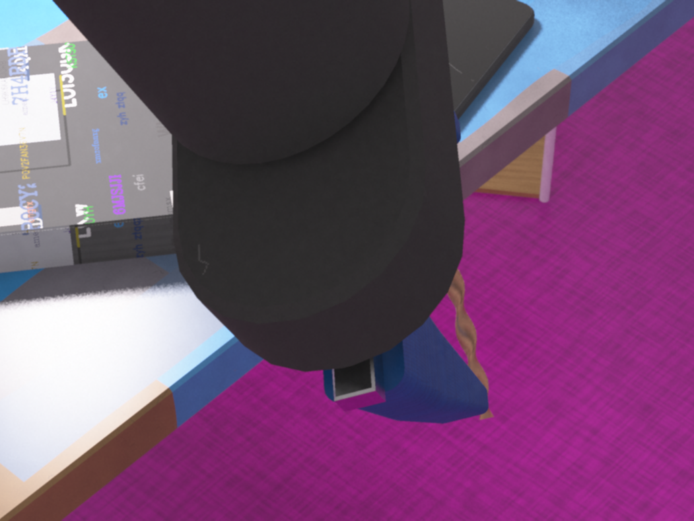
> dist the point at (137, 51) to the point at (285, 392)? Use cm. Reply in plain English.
Measured in 3D, the distance from the point at (137, 51) to the point at (285, 392) is 186.9 centimetres.
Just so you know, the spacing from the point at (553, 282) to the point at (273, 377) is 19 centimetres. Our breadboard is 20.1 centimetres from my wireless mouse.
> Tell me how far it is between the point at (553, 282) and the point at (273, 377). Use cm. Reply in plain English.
Measured in 3D, the distance from the point at (553, 282) to the point at (273, 377) is 19 centimetres.
